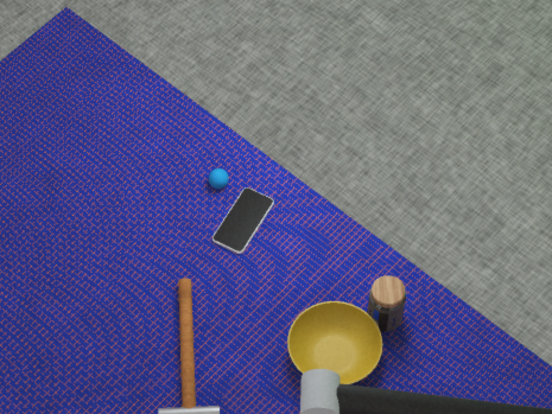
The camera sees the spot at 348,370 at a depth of 3.07 metres.
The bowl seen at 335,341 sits 3.11 metres from the camera.
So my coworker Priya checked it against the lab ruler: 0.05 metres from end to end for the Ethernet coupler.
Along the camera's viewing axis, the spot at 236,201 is 3.26 metres out.
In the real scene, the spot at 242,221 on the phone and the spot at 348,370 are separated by 0.38 metres, point to point.
